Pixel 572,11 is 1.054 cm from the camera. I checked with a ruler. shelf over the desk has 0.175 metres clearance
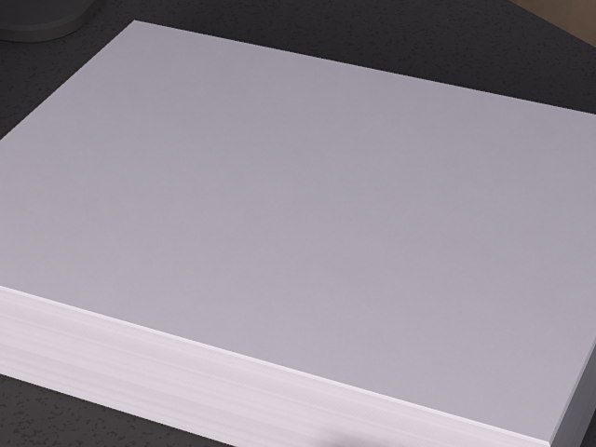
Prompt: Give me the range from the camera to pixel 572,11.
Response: That 1.054 cm doesn't fit this picture. I'd estimate 1.054 metres.

